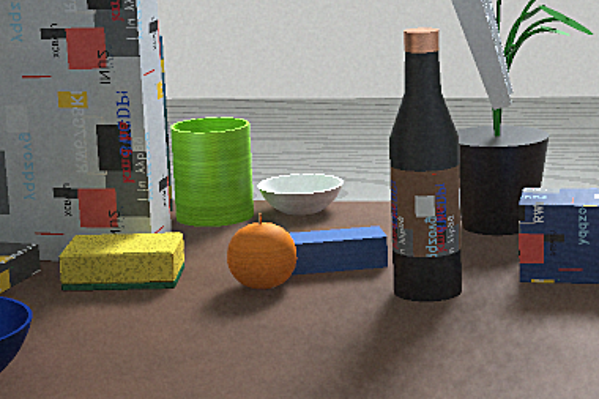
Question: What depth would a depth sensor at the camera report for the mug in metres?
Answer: around 1.53 m

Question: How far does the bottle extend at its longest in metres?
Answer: around 0.23 m

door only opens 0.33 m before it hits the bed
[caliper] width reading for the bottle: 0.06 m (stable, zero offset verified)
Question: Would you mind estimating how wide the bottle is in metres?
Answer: 0.06 m

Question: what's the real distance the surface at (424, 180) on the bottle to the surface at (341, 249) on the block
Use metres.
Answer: around 0.15 m

